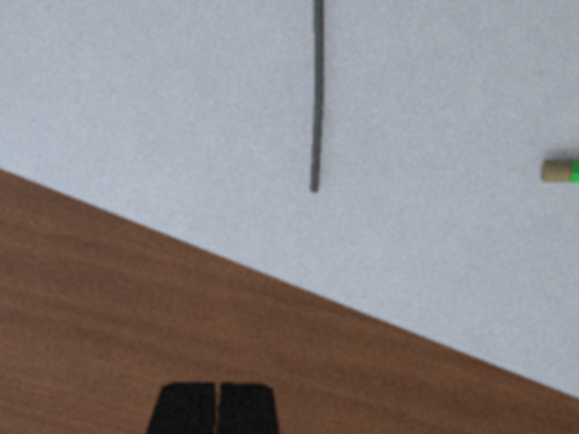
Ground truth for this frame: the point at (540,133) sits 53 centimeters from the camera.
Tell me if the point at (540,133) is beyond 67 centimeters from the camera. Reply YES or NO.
NO.
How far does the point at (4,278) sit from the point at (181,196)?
Straight line: 15 centimeters.
